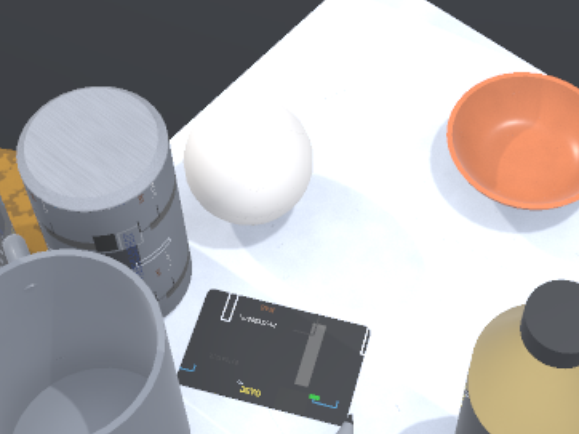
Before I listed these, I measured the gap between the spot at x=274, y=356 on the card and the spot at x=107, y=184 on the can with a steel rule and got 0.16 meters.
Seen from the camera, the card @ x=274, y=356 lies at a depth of 0.71 meters.
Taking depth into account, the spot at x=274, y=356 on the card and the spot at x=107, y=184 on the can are 0.16 meters apart.
